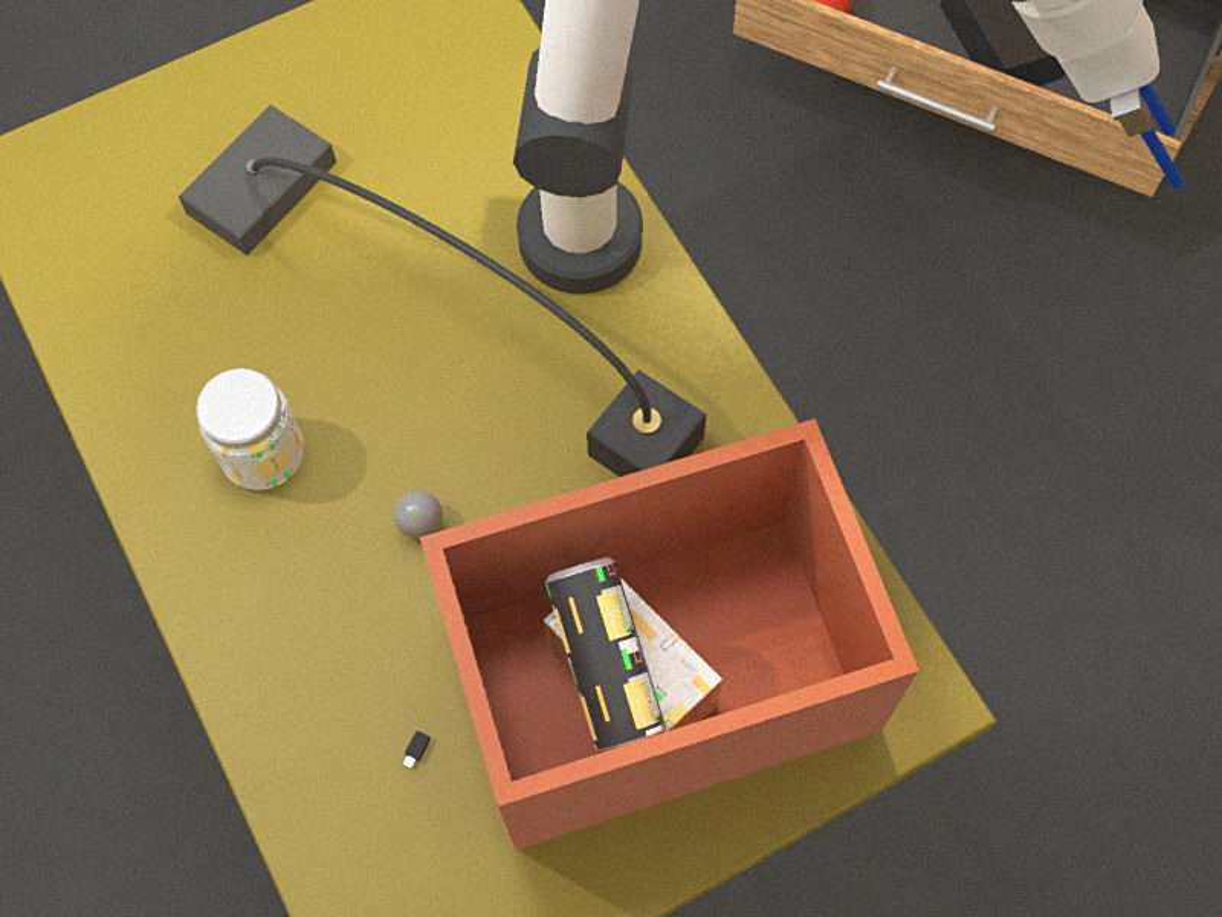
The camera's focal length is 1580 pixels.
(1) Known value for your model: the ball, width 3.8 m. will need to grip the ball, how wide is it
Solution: It looks closer to 3.8 centimeters, so I'd double-check that 3.8 m.
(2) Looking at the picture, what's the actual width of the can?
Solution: 5.2 centimeters.
